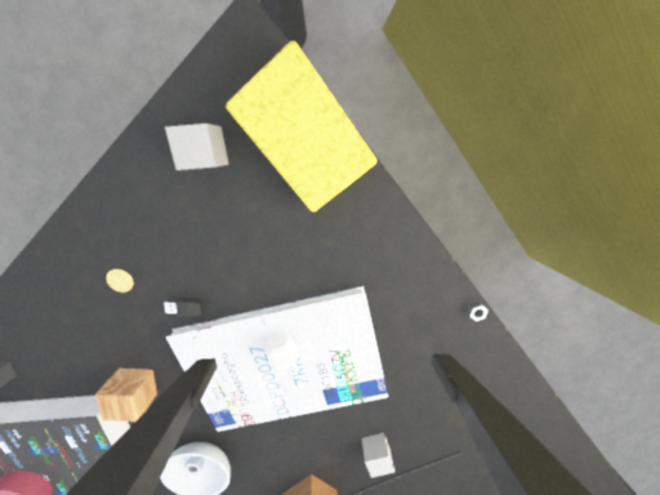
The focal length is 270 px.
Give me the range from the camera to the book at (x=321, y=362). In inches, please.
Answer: 11.4
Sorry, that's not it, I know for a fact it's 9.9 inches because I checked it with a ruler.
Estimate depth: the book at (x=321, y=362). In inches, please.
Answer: 9.9
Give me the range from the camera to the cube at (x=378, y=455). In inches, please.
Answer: 11.1
